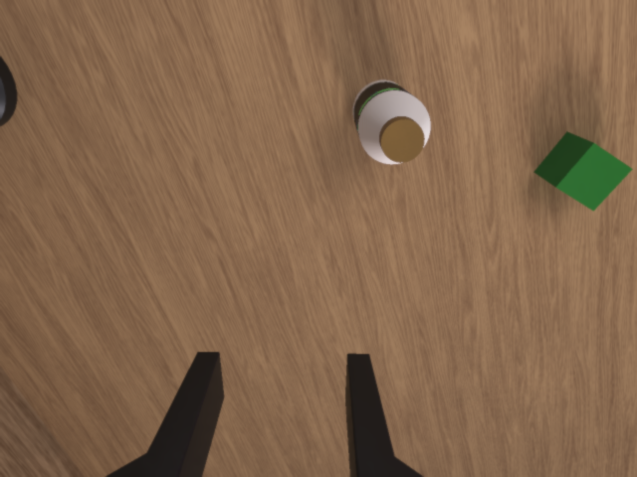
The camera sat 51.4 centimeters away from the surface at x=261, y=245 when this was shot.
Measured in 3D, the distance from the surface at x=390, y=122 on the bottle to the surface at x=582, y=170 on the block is 22.5 centimeters.
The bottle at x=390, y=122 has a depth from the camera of 31.7 centimeters.
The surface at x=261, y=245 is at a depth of 51.4 centimeters.
